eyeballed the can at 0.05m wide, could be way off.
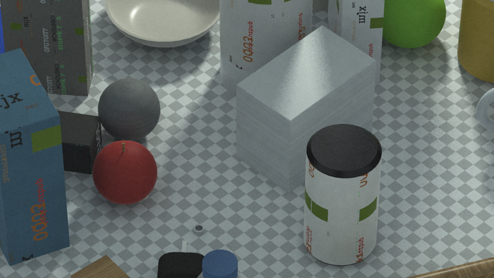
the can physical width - 0.06m
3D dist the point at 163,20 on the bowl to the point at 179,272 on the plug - 0.36m
